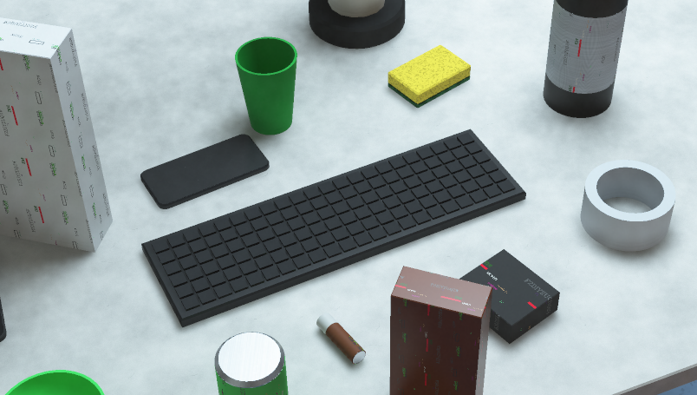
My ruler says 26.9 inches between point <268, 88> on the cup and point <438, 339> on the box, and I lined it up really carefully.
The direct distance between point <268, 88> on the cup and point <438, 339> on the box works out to 26.9 inches.
